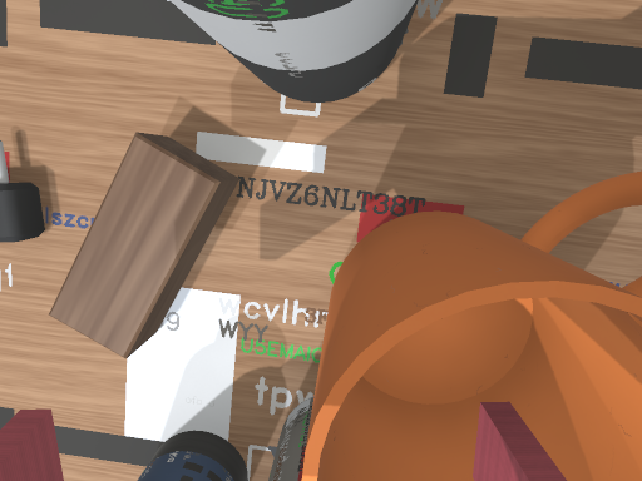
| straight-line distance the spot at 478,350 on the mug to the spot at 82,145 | 187 millimetres |
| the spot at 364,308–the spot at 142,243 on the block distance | 96 millimetres |
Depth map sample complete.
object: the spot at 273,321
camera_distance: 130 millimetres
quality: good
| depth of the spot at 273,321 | 130 millimetres |
